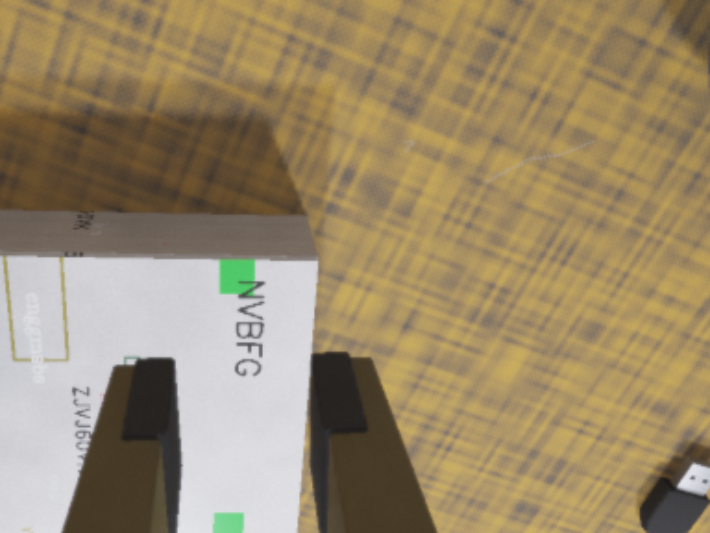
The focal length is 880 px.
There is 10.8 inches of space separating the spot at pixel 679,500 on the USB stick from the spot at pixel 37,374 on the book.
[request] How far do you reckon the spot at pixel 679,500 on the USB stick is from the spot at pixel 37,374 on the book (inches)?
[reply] 10.8 inches.
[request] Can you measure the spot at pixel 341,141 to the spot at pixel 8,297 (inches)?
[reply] 4.9 inches.
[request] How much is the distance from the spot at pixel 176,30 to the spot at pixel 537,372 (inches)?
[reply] 7.7 inches.
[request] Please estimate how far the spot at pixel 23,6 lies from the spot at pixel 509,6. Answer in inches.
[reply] 6.2 inches.
